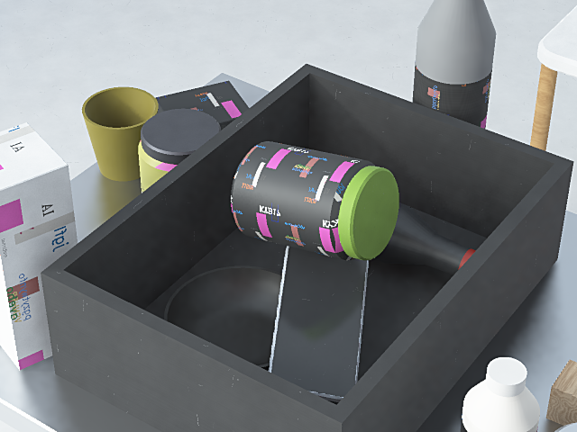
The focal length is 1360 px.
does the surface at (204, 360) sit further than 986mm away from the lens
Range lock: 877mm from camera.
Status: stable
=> no
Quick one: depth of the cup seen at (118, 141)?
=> around 1145mm
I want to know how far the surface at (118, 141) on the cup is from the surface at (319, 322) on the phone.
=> around 269mm
